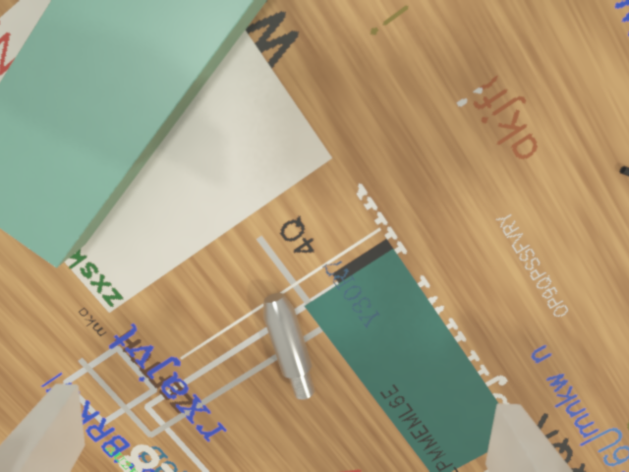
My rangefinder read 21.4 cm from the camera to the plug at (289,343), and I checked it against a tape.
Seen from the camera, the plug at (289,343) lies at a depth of 21.4 cm.
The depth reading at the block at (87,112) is 16.8 cm.
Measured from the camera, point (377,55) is 19.5 cm away.
